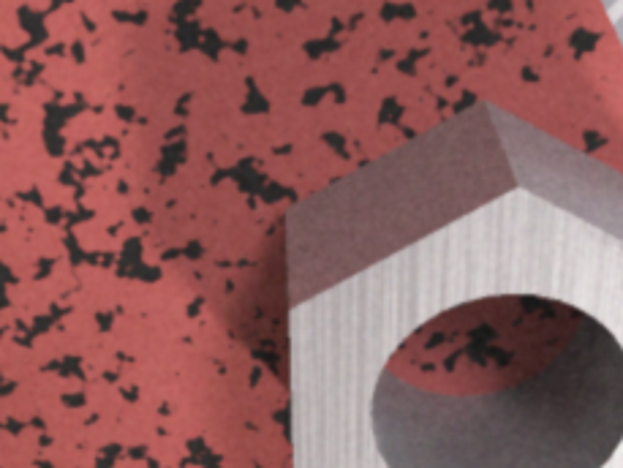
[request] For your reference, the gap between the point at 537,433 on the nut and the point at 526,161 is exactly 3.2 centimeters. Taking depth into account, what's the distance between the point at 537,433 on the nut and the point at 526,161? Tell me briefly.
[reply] 3.2 centimeters
